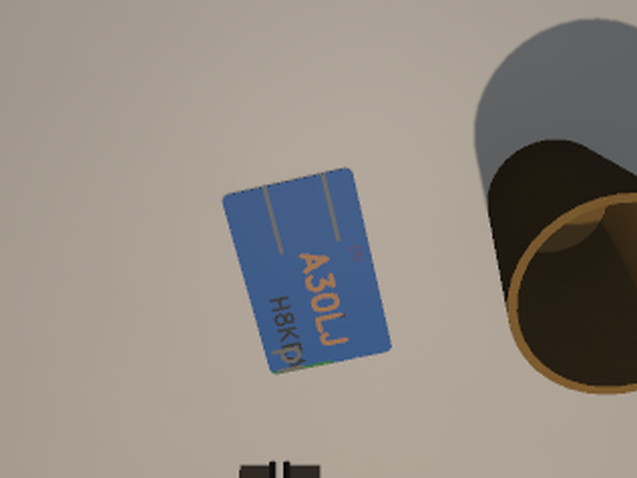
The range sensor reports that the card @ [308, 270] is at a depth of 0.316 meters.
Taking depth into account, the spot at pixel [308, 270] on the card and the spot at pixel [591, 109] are 0.103 meters apart.
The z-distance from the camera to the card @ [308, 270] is 0.316 meters.
